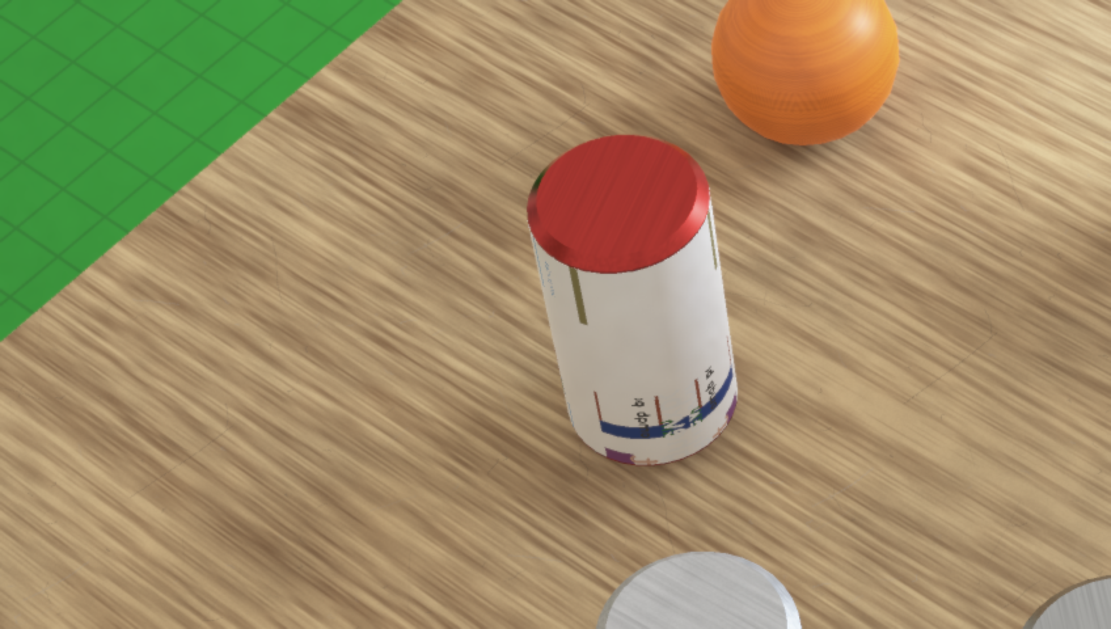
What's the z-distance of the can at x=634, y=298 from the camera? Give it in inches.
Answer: 42 inches
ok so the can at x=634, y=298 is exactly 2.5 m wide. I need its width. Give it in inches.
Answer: That 2.5 m doesn't fit this picture. I'd estimate 2.5 inches.
